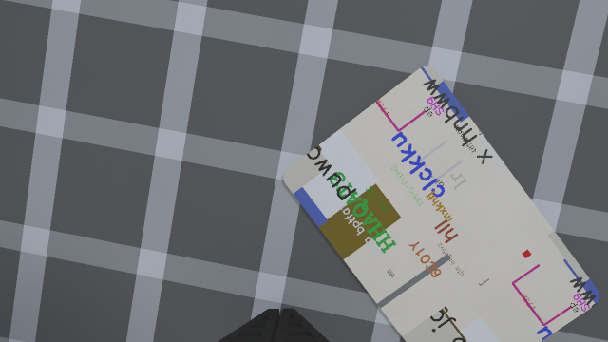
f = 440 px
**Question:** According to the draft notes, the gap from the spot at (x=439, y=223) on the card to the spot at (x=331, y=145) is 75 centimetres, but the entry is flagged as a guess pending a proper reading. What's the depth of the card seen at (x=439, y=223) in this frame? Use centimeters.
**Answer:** 12.9 centimetres

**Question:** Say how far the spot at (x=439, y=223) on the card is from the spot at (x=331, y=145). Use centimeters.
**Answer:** 3.9 centimetres

